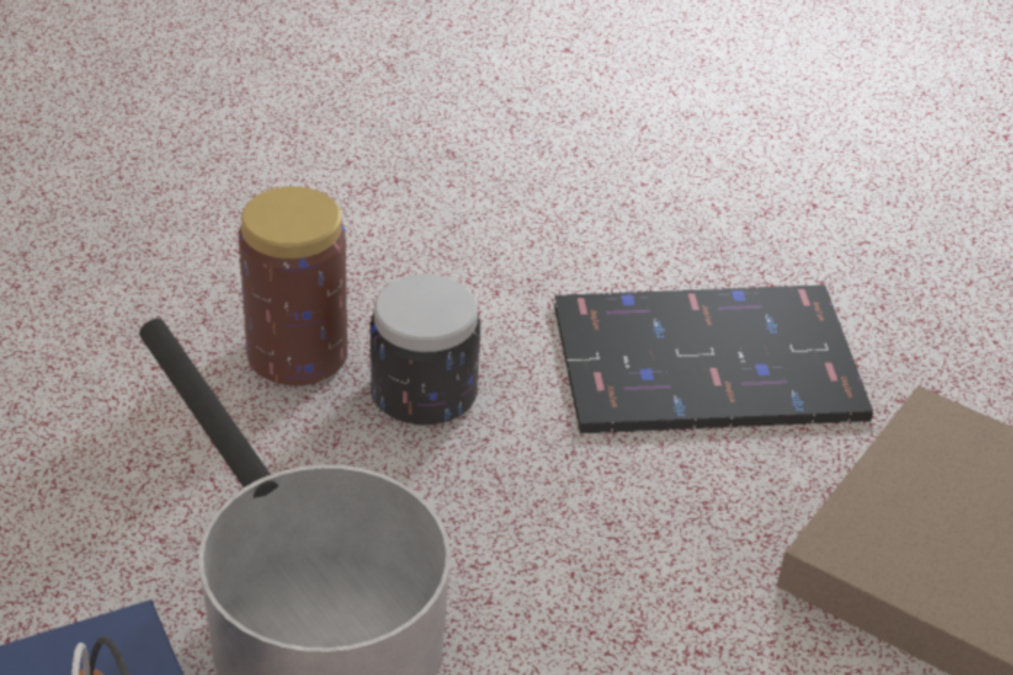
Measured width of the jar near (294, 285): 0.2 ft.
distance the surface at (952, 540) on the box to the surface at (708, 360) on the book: 0.7 ft.
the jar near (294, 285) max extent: 0.4 ft.
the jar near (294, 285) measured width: 0.2 ft.
